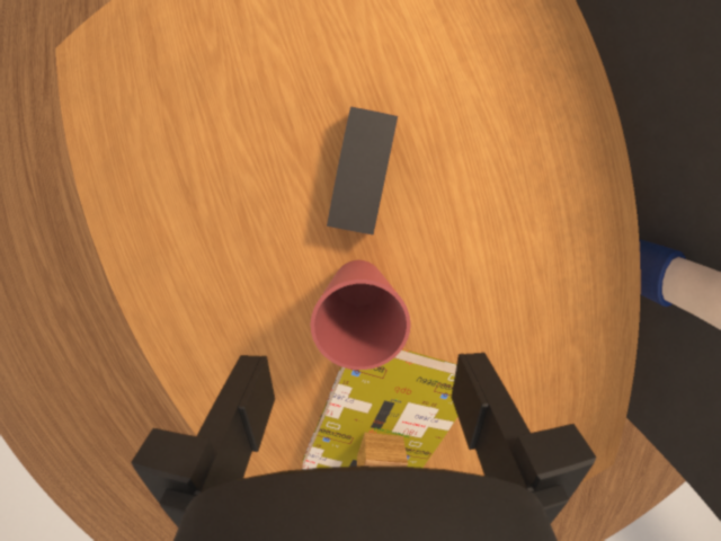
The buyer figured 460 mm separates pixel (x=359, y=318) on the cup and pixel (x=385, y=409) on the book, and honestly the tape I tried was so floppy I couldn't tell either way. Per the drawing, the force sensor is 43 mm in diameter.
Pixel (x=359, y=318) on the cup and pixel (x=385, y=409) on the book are 124 mm apart.
